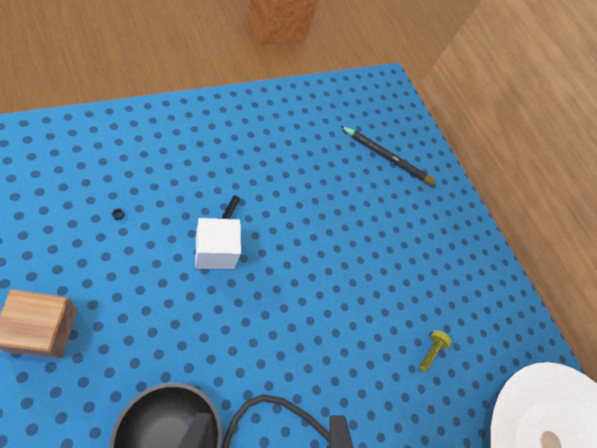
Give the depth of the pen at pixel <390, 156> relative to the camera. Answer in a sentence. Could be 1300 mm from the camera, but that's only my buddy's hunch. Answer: The z-distance from the camera to the pen at pixel <390, 156> is 501 mm.
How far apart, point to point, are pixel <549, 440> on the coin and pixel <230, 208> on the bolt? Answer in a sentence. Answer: Pixel <549, 440> on the coin and pixel <230, 208> on the bolt are 382 mm apart.
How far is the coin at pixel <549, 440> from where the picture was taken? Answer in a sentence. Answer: The scene depth at the coin at pixel <549, 440> is 407 mm.
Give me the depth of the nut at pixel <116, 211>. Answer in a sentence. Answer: The scene depth at the nut at pixel <116, 211> is 390 mm.
